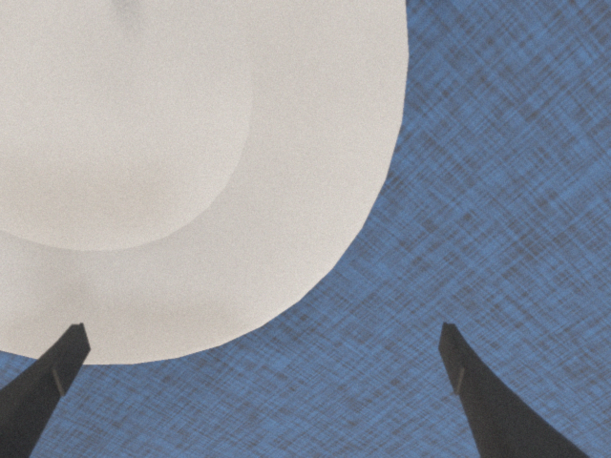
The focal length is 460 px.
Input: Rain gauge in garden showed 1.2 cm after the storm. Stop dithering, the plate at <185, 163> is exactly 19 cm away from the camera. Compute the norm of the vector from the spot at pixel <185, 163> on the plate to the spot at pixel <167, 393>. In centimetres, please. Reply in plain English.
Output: Going straight from the spot at pixel <185, 163> on the plate to the spot at pixel <167, 393> covers 14.2 cm.
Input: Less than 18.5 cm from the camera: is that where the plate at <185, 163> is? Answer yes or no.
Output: No.
